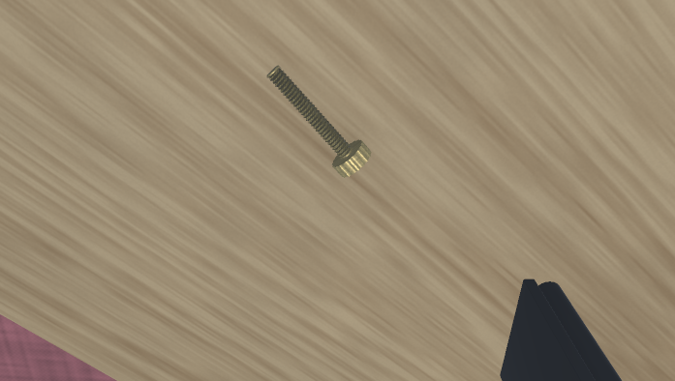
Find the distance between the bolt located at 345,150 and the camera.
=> 15.4 centimetres
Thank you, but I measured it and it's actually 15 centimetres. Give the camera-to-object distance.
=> 15 centimetres
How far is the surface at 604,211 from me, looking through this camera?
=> 16.9 centimetres
